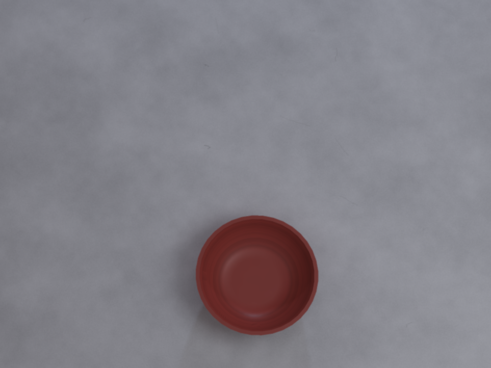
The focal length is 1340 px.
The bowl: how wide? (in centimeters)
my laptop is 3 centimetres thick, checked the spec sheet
~9 centimetres
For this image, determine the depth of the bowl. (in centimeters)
~105 centimetres
